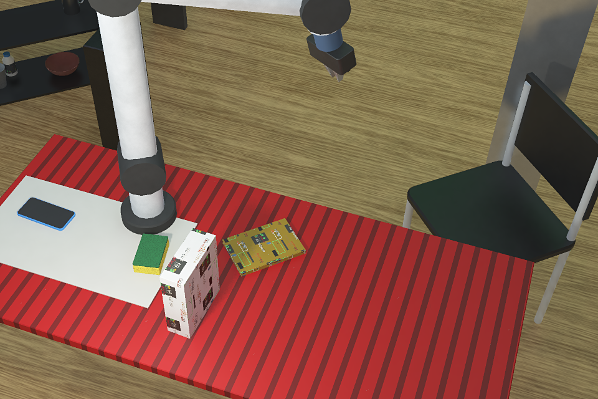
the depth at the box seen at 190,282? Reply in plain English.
Relative to the camera, the box seen at 190,282 sits at a depth of 1.79 meters.

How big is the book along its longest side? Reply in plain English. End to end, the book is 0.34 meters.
The span of the book along its longest direction is 0.34 meters.

